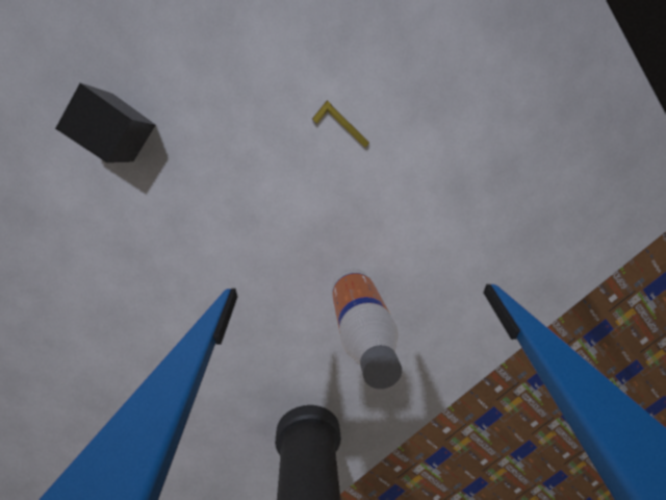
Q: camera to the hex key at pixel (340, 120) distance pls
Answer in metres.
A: around 0.315 m
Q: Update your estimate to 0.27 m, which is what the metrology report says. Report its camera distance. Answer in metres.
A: 0.27 m
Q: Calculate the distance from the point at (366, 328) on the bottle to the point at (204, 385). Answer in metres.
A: around 0.229 m
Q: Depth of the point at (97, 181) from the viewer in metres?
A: around 0.272 m
